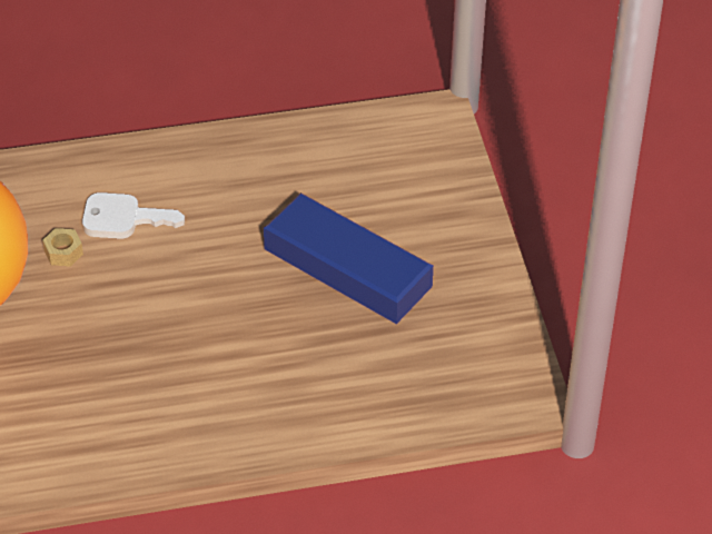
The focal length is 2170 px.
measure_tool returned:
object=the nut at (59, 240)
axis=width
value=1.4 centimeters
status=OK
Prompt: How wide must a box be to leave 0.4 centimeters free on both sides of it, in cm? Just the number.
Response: 2.2

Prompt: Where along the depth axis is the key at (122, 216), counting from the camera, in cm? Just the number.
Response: 80.9

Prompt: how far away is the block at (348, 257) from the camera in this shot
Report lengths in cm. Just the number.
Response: 78.2

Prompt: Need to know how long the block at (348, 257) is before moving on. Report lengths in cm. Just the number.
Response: 6.2

